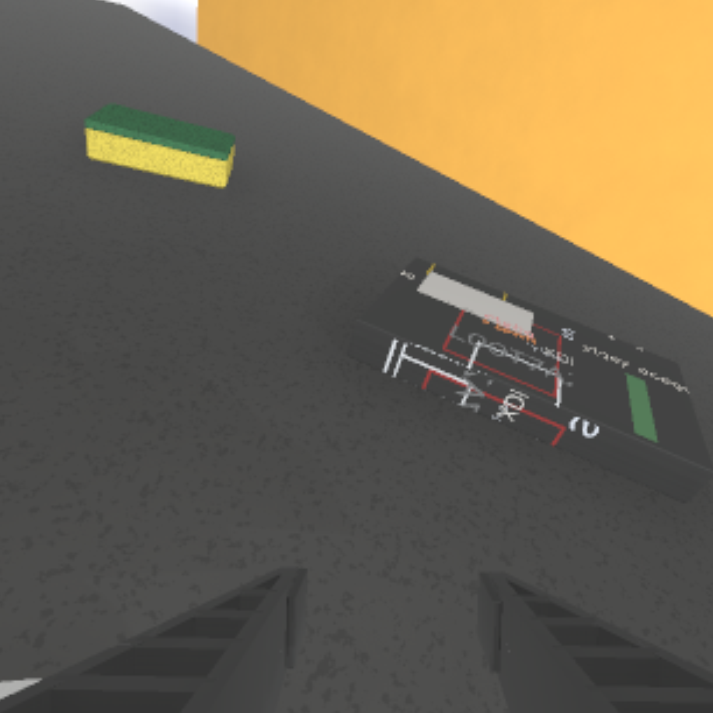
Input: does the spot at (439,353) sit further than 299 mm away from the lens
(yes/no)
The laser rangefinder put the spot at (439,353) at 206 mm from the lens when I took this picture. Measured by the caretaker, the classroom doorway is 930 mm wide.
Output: no
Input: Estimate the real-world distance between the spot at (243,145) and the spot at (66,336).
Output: 318 mm
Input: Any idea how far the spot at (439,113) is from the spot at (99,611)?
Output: 760 mm
